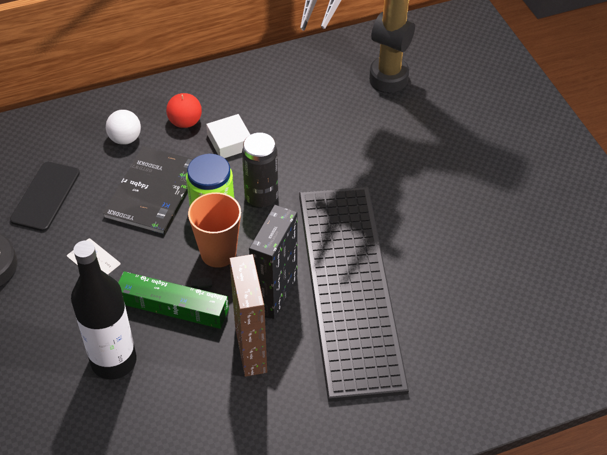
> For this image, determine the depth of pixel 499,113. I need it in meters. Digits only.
2.06
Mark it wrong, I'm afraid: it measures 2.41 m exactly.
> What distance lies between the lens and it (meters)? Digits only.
2.41
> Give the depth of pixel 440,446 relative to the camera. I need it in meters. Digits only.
1.88
